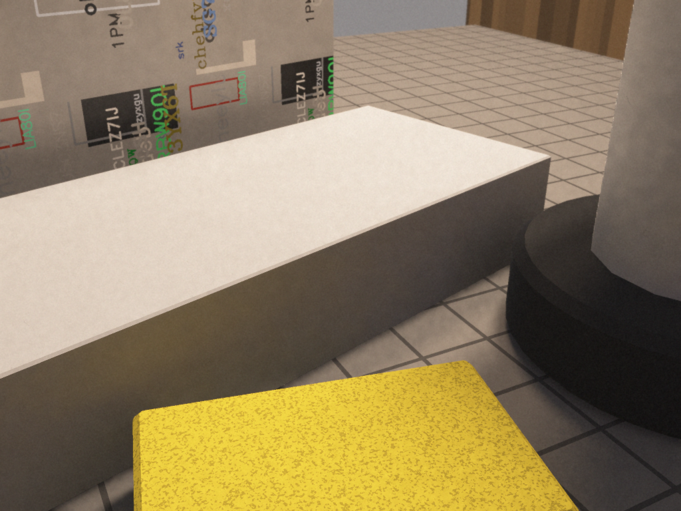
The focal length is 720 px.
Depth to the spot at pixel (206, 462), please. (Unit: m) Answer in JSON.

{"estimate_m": 0.181}

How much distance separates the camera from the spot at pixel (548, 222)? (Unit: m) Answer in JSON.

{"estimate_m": 0.291}

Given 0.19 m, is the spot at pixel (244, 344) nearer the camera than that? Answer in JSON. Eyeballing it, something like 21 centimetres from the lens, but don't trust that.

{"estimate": false}

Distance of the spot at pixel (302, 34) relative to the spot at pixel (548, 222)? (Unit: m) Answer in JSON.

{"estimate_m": 0.182}

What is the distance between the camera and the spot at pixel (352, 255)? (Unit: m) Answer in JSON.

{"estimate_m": 0.253}

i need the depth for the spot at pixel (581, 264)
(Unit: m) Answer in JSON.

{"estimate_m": 0.258}

